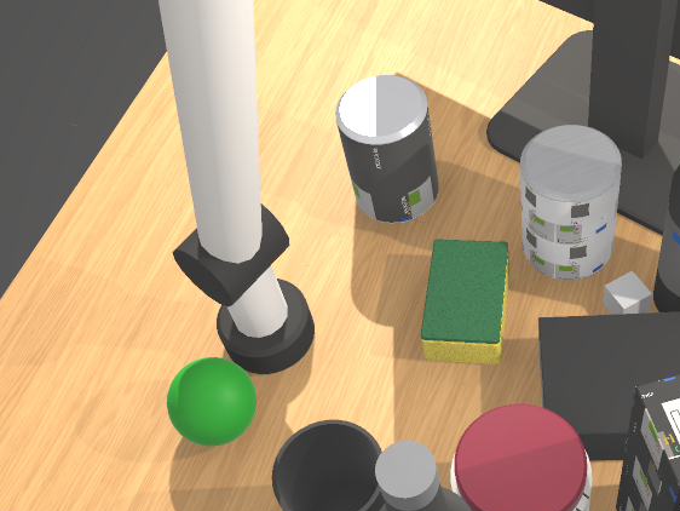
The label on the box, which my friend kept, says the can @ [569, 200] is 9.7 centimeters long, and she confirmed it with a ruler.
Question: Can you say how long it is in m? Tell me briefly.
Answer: Based on your figure, 0.097 m.

